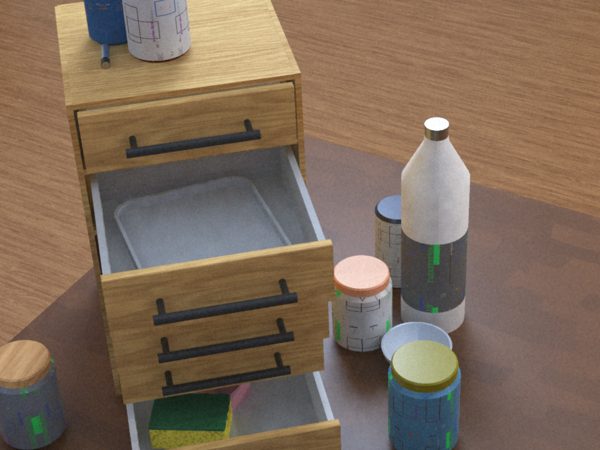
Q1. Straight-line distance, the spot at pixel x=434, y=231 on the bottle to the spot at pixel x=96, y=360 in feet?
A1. 1.6 feet

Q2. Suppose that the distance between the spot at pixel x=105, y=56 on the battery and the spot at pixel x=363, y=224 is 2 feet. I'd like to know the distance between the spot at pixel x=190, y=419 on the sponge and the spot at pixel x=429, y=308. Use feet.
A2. 1.2 feet

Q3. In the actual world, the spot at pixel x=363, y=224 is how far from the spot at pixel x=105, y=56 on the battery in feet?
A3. 2 feet

